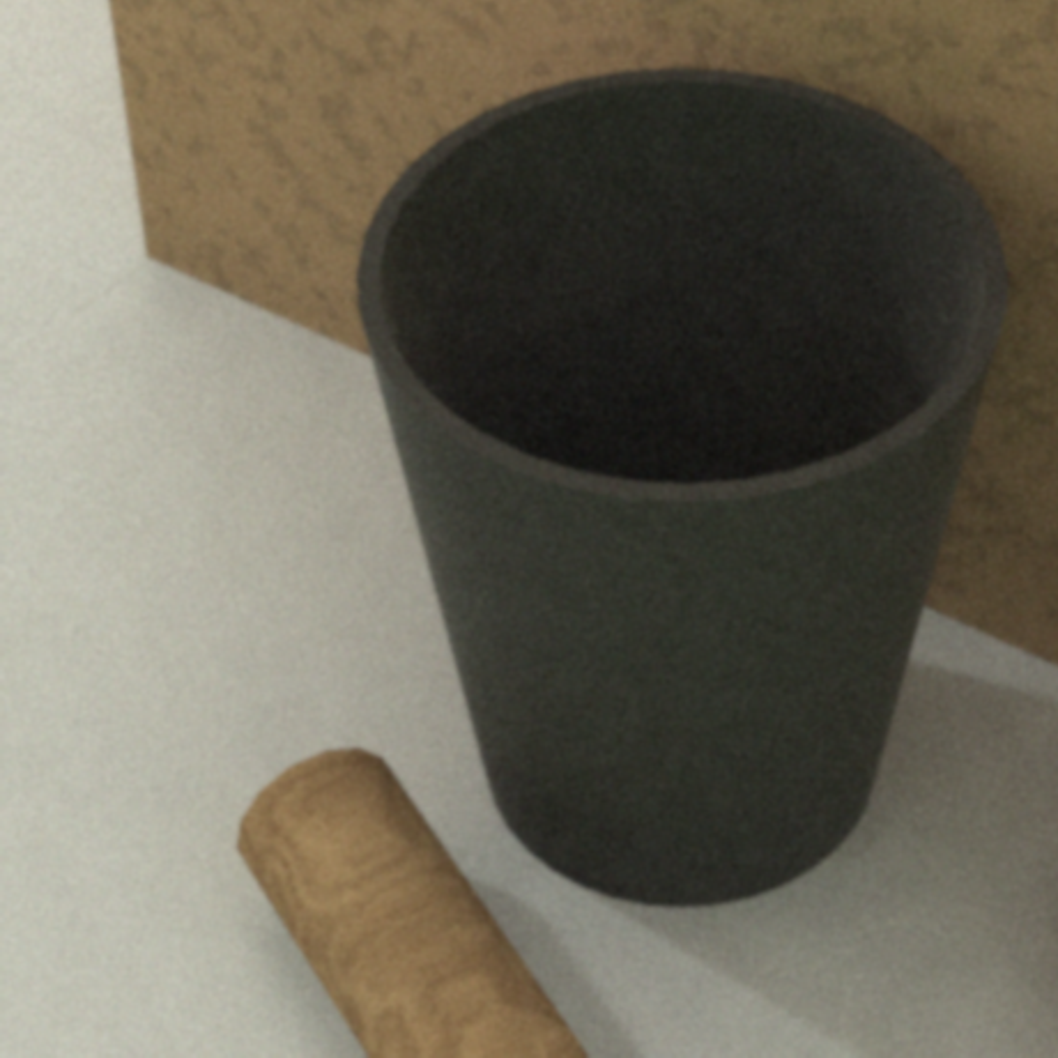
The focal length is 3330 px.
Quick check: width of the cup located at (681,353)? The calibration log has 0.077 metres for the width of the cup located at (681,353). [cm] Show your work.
Real span = 7.7 cm (your figure)
There's nothing to calculate: the width is 7.7 cm.
